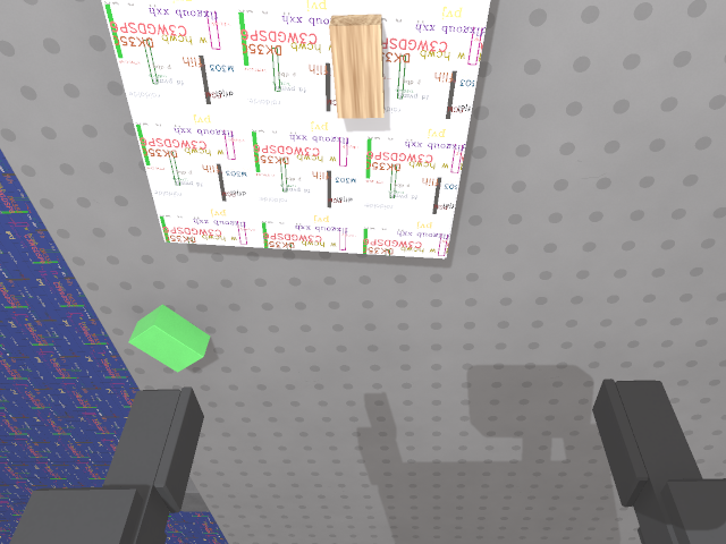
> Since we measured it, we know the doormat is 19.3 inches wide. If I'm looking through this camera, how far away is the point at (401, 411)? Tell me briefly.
It's about 18 inches away.
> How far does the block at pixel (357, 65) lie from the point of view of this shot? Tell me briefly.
Around 9.3 inches.
